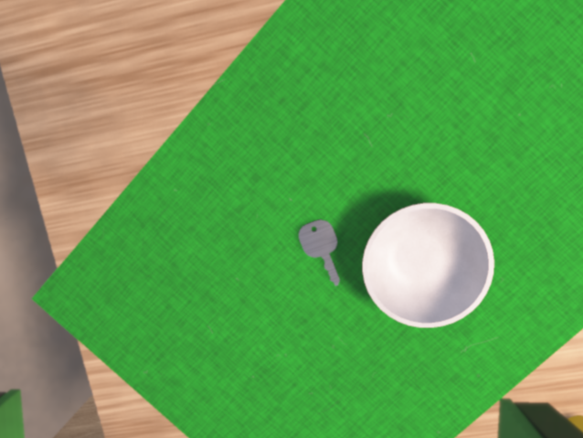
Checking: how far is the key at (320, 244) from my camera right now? 33.6cm
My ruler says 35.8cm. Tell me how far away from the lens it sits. 35.8cm
